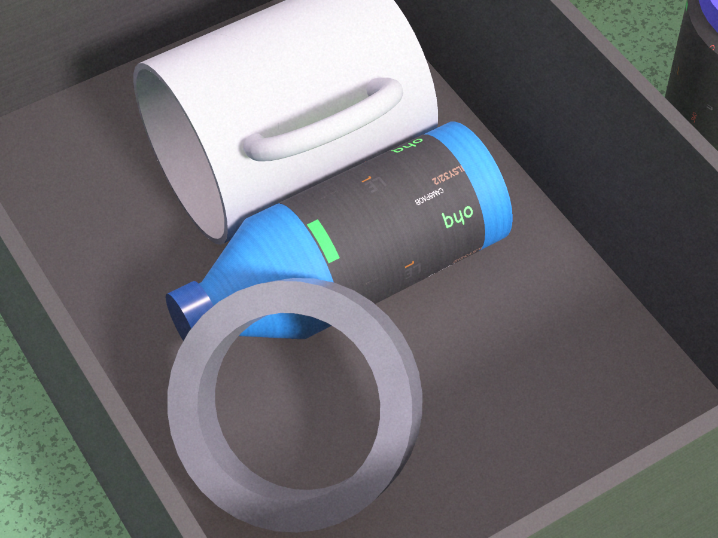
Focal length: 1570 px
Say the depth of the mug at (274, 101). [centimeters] Approximately 68.7 centimetres.
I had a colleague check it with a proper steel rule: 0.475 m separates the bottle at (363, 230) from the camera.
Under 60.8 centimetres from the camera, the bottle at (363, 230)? Yes.
